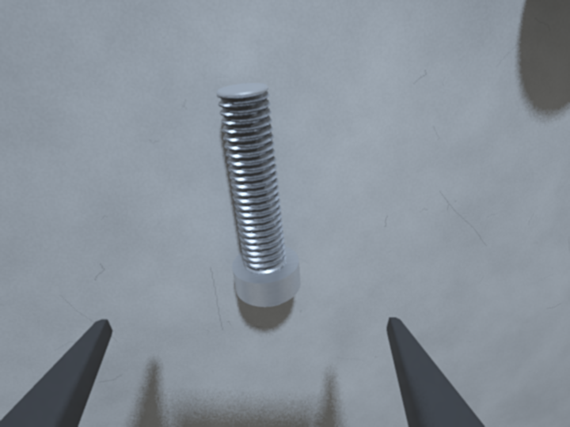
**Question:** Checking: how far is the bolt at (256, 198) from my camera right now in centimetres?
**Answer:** 12.6

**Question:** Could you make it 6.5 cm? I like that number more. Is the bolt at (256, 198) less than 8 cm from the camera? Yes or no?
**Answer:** no

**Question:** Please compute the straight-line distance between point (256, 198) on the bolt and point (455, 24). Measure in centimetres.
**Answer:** 9.2

